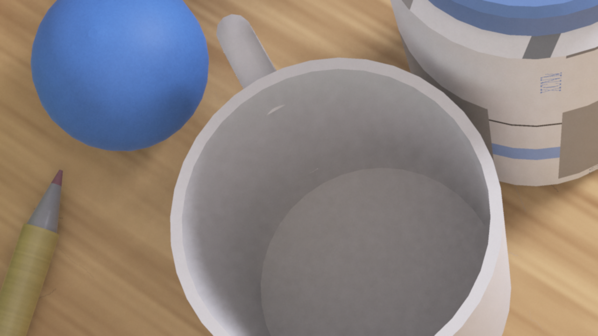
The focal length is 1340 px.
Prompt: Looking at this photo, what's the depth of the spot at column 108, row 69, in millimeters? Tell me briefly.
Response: Approximately 403 mm.

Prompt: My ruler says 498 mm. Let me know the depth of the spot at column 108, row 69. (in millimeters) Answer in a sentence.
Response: The stated value is 498 mm.

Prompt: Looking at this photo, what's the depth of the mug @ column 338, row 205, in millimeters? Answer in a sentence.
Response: The camera is 534 mm from the mug @ column 338, row 205.

